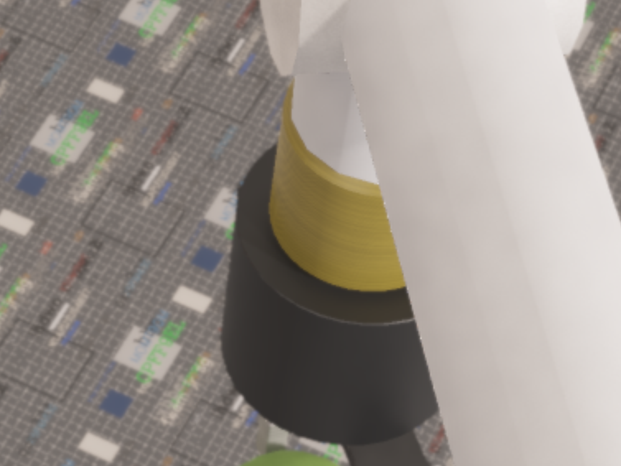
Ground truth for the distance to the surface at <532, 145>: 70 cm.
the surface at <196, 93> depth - 247.3 cm
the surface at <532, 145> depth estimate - 70 cm
